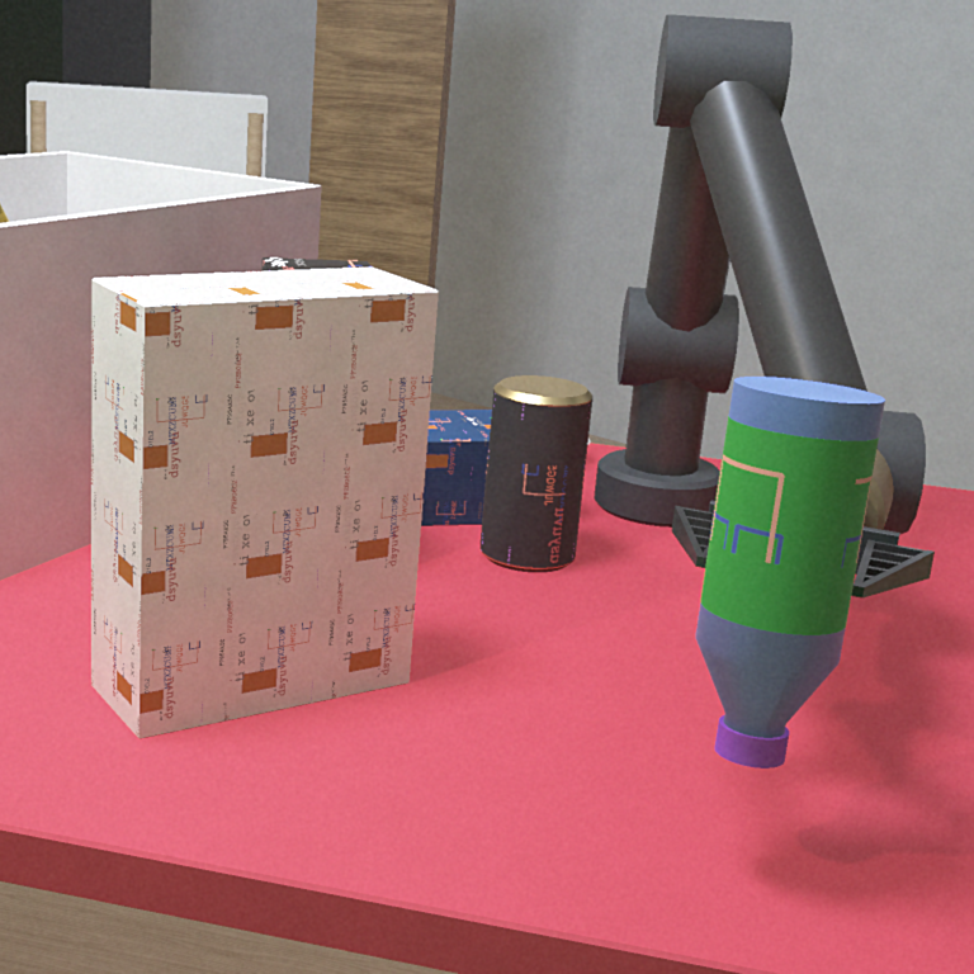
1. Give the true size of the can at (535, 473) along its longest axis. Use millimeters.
The true length of the can at (535, 473), not its pixel size, is 130 mm.
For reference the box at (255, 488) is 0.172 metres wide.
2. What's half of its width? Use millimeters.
That would be 86 mm.
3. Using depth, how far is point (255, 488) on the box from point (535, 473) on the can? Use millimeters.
The straight-line distance between point (255, 488) on the box and point (535, 473) on the can is 291 mm.
